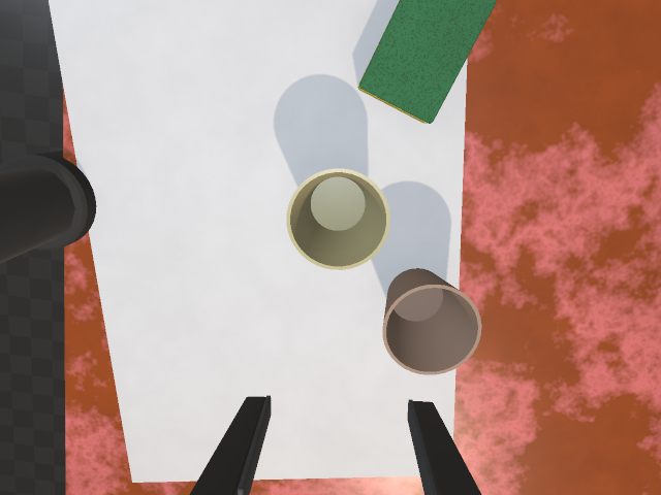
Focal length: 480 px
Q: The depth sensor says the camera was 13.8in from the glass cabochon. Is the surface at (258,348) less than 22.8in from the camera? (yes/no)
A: Yes
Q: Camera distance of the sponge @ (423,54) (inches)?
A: The depth is 15.4in.
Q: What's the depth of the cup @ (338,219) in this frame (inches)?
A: Around 17.9in.
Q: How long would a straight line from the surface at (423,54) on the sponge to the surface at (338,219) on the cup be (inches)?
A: It comes to 6.4in.
